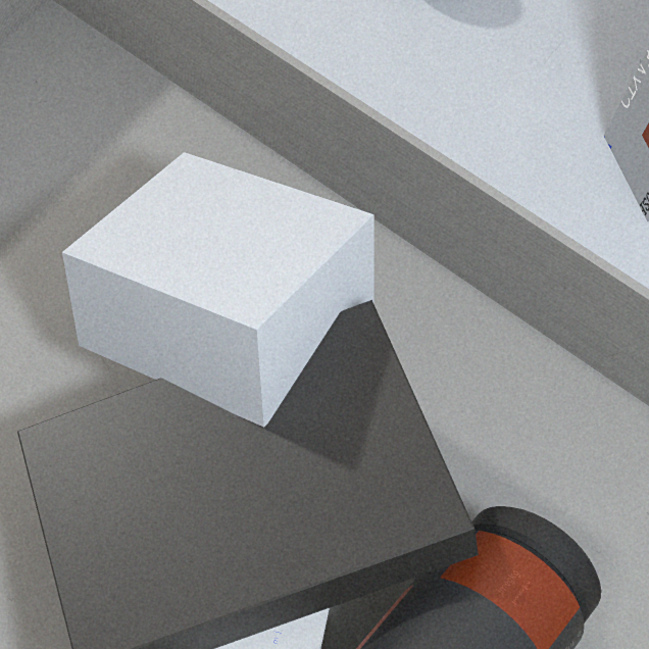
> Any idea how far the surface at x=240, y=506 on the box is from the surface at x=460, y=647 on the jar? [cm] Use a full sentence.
A string stretched from the surface at x=240, y=506 on the box to the surface at x=460, y=647 on the jar would measure 9.8 cm.
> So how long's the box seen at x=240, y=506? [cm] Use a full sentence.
The overall length of the box seen at x=240, y=506 works out to 15.8 cm.
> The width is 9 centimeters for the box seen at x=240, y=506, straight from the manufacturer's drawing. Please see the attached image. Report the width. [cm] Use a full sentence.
The box seen at x=240, y=506 has a width of 9 cm.
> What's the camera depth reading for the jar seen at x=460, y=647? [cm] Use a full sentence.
The camera is separated from the jar seen at x=460, y=647 by 49.3 cm.
